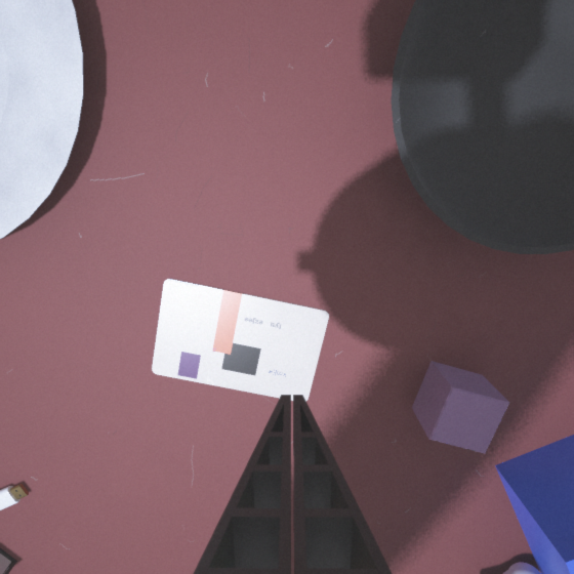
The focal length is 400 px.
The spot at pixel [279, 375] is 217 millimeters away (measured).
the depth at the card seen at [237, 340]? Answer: 212 millimeters
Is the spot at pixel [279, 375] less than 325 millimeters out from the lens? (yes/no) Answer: yes
